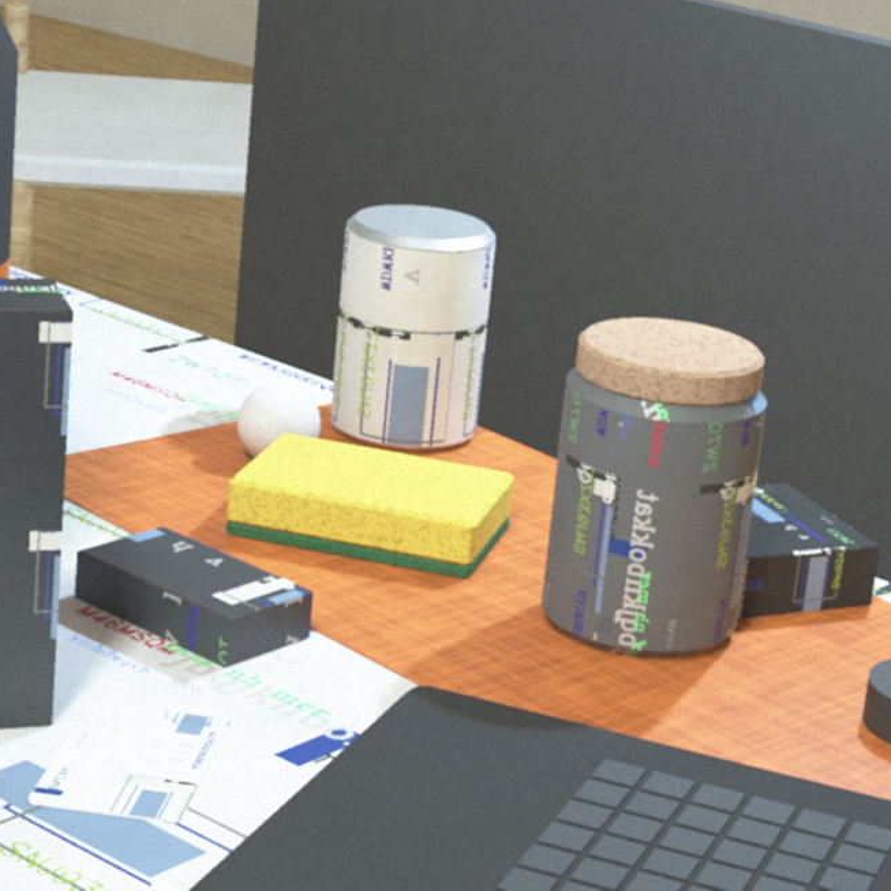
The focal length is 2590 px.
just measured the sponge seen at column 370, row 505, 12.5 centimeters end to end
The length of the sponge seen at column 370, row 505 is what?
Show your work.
Actual size ≈ 12.5 cm (your figure)
So the length is 12.5 cm.
